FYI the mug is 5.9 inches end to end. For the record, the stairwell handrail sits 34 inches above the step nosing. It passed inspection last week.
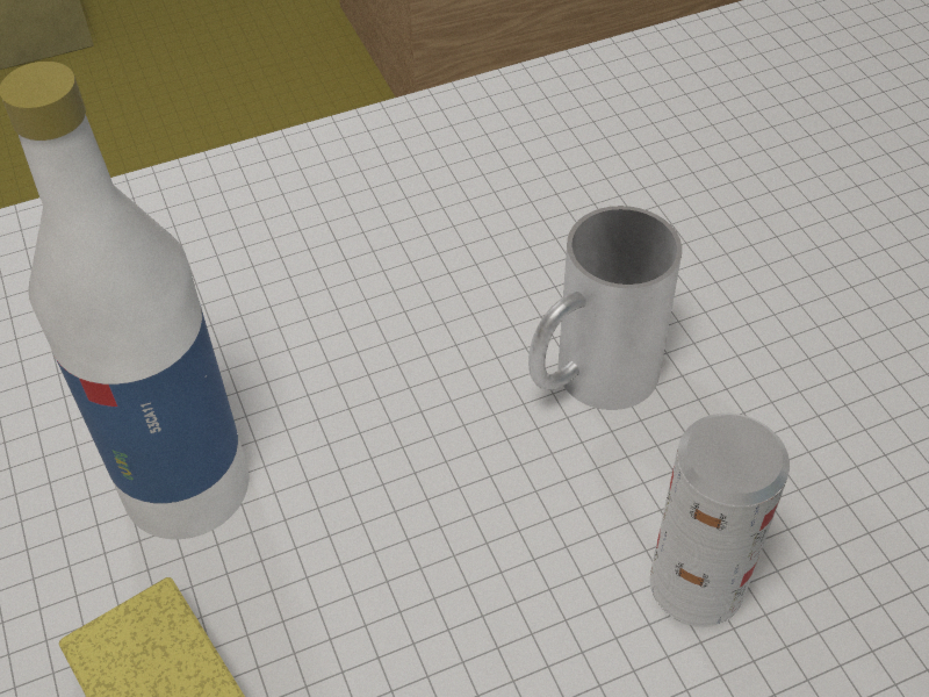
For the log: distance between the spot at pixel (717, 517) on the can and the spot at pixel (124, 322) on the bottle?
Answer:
About 13.5 inches
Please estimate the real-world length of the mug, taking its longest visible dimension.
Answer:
5.9 inches
